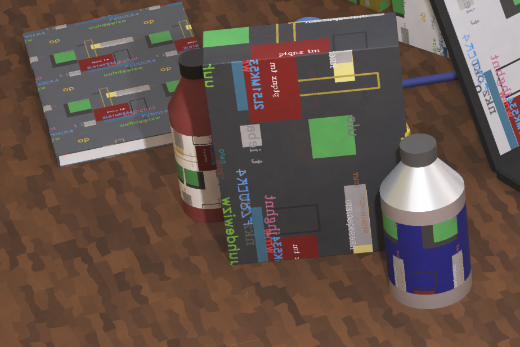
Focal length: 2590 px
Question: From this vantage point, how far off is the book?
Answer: 8.2 ft

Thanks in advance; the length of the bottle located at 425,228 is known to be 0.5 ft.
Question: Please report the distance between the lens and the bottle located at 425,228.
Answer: 7 ft

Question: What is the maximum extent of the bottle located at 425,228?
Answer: 0.5 ft

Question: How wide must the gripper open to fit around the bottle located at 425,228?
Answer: 0.2 ft

